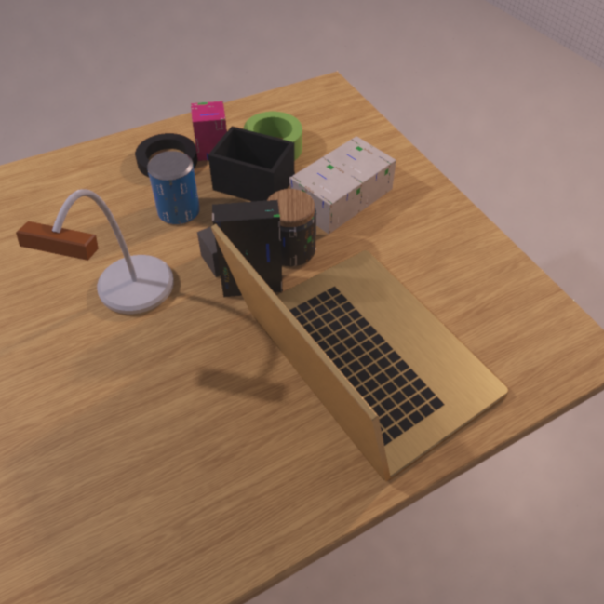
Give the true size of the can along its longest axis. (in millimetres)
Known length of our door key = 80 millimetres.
123
